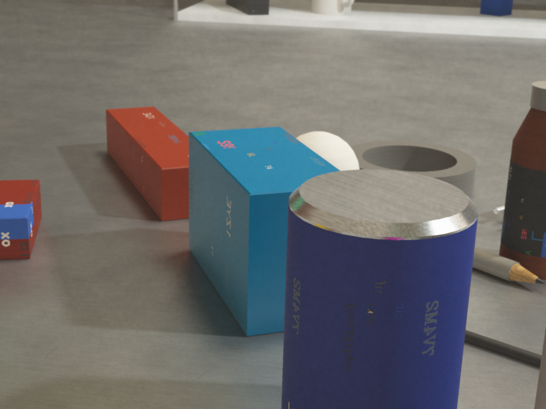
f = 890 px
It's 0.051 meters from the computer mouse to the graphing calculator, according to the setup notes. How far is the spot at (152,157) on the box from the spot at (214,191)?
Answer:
0.15 meters
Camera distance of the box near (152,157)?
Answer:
0.64 meters
